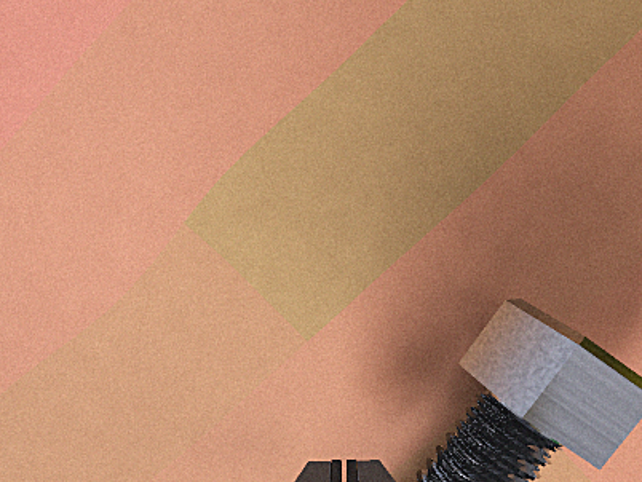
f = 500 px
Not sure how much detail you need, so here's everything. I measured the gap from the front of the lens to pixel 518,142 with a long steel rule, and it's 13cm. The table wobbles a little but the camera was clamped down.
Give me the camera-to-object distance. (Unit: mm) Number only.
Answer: 130
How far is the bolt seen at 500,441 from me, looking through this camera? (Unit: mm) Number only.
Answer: 108
